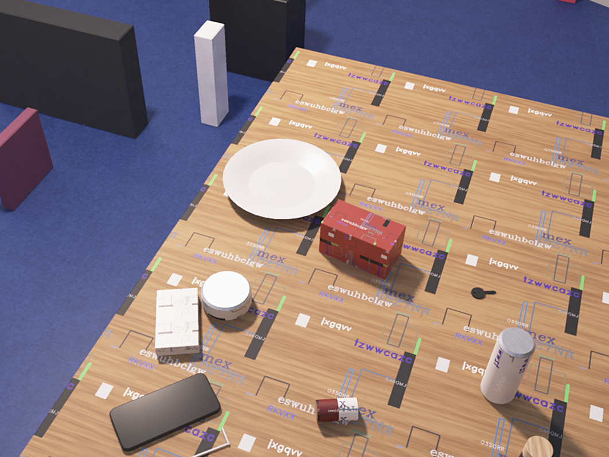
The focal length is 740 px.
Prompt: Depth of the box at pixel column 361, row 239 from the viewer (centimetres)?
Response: It's about 128 centimeters away.

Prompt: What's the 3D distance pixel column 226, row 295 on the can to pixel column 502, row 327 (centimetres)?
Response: That's roughly 46.5 centimeters.

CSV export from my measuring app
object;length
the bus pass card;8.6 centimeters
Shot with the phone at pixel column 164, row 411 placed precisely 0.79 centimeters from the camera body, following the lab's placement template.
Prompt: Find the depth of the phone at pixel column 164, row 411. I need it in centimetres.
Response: It looks closer to 111.3 centimeters, so I'd double-check that 0.79 centimeters.

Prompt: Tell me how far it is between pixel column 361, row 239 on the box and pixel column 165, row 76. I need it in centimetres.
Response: Somewhere around 223.2 centimeters.

